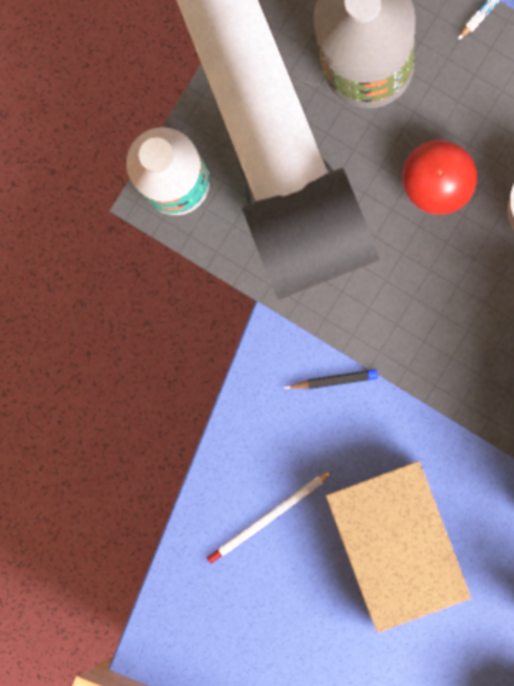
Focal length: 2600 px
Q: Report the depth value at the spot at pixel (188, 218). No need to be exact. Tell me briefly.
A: 2.5 metres from the camera.
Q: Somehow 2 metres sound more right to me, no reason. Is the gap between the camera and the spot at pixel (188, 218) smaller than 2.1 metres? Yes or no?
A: no
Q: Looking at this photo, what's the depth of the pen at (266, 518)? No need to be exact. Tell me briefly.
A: Approximately 2.5 metres.
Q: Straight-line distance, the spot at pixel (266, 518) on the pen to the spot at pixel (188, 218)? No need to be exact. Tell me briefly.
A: I get 0.3 metres.
